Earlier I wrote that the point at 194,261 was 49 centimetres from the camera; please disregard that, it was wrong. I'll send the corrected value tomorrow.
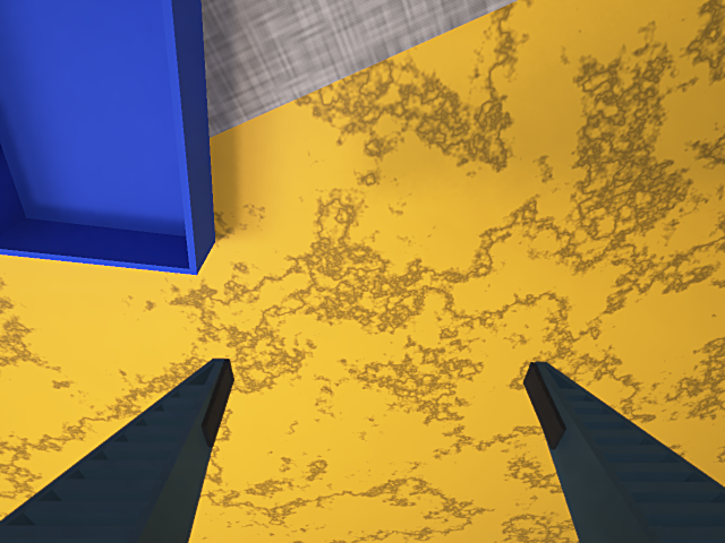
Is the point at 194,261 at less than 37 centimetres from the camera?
Yes.
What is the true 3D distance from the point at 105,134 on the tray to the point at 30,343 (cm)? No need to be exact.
About 16 centimetres.
